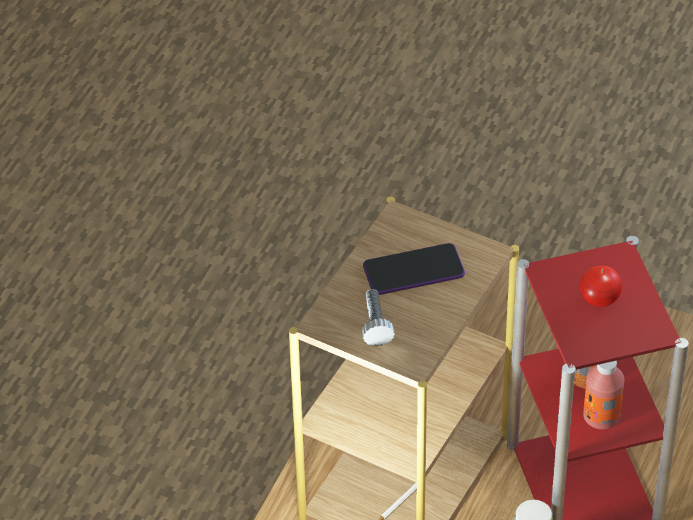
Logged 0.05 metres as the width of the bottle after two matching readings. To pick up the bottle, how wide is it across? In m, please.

0.05

